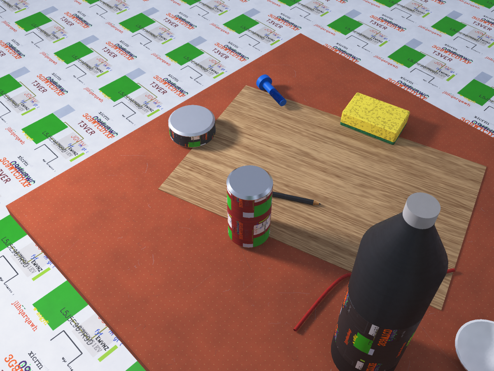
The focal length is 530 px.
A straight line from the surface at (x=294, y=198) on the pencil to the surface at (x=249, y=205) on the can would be 6.2 inches long.
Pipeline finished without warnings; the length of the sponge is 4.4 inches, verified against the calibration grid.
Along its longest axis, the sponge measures 4.4 inches.
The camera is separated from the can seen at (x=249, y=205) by 29.2 inches.
